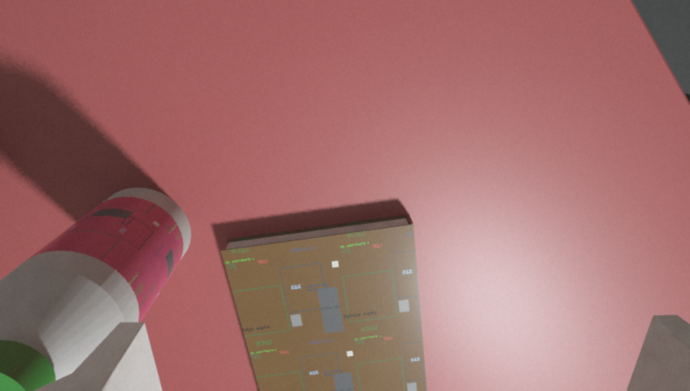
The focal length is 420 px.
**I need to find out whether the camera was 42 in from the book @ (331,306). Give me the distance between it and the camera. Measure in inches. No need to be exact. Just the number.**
11

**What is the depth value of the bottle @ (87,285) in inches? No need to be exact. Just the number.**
7

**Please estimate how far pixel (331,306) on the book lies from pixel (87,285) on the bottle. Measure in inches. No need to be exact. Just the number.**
6

